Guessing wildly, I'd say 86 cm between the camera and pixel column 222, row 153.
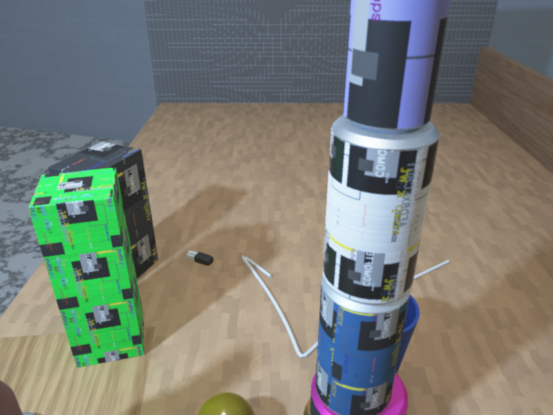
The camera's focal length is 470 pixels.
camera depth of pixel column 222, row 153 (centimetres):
105
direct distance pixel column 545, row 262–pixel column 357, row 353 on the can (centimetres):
49
